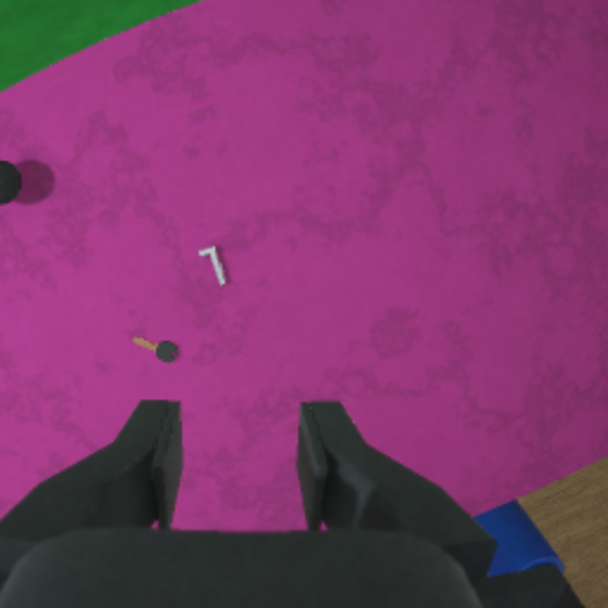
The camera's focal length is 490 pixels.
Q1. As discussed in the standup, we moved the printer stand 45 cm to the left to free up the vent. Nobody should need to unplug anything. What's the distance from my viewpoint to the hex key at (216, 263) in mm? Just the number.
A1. 401

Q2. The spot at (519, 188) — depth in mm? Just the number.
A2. 416

